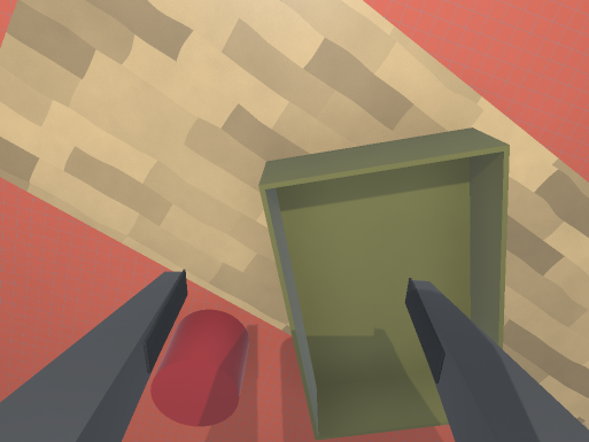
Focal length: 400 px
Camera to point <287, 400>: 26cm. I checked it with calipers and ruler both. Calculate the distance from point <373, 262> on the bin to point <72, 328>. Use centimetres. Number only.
18.1
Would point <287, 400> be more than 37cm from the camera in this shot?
no
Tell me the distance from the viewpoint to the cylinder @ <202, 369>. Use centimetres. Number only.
19.7
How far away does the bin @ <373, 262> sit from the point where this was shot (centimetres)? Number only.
21.5
